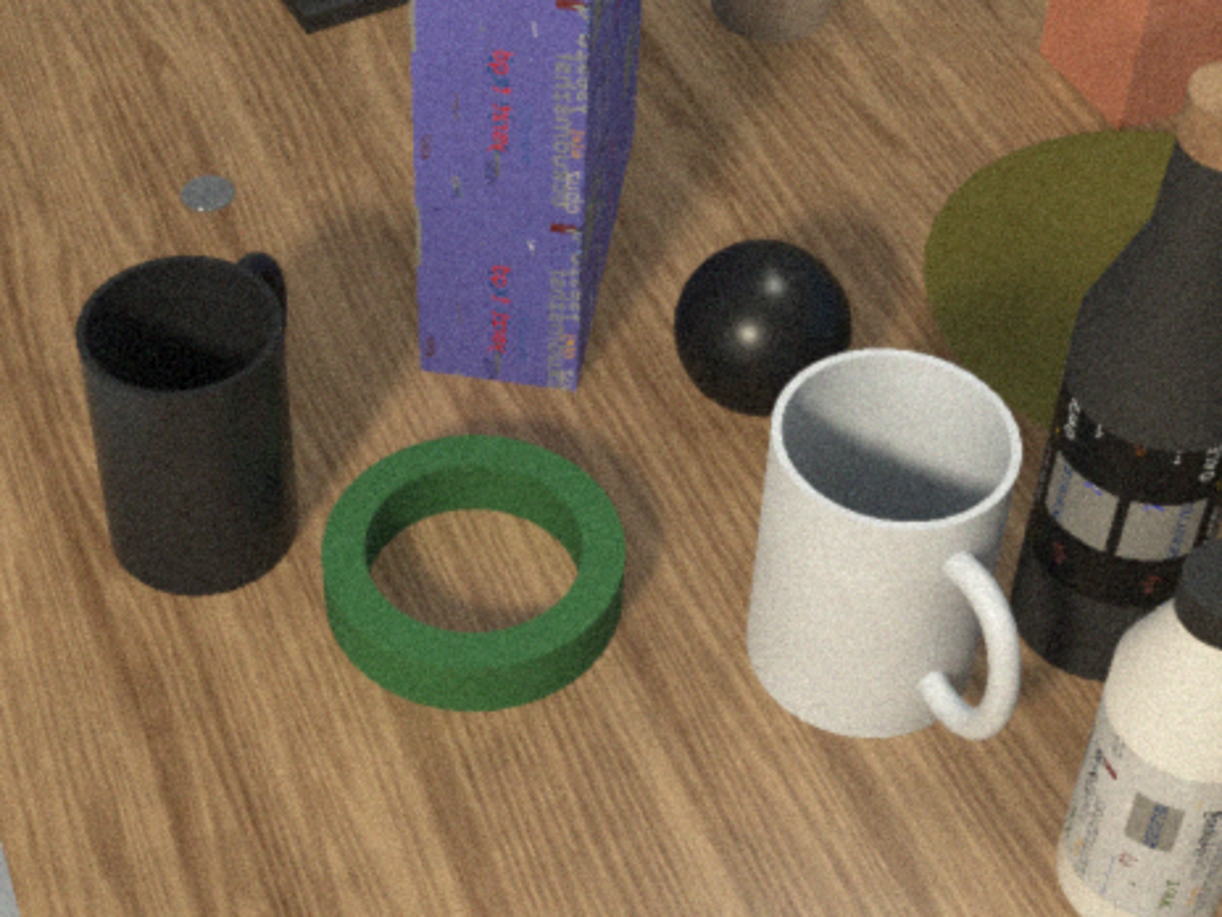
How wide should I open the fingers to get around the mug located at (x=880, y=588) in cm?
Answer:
The width of the mug located at (x=880, y=588) is 7.6 cm.
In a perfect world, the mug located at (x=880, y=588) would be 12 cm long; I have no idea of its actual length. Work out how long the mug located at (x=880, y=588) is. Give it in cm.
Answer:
The span of the mug located at (x=880, y=588) along its longest direction is 12.9 cm.
